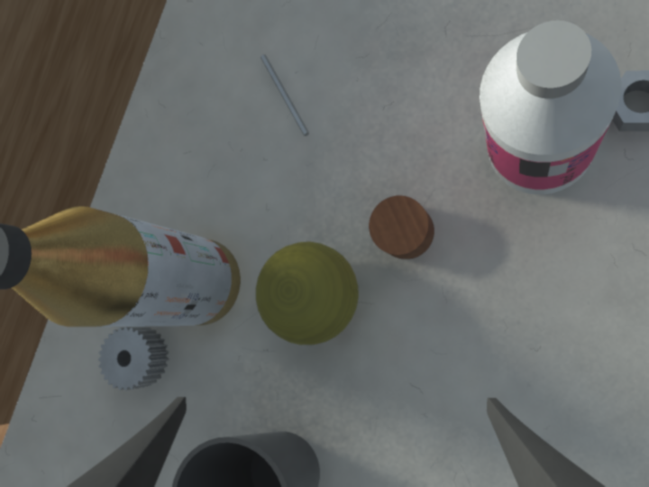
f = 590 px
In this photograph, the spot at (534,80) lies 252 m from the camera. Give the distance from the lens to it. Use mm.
It looks closer to 252 mm, so I'd double-check that 252 m.
